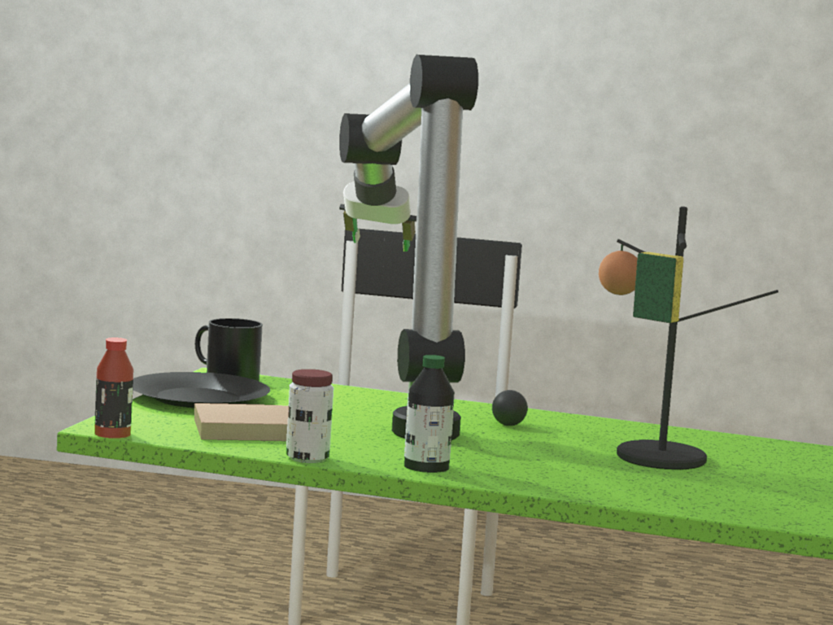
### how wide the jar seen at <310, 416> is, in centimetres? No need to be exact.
~6 centimetres

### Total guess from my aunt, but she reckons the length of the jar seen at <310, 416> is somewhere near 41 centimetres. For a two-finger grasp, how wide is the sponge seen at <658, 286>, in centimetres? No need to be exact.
~6 centimetres

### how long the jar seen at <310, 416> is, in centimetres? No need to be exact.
~13 centimetres

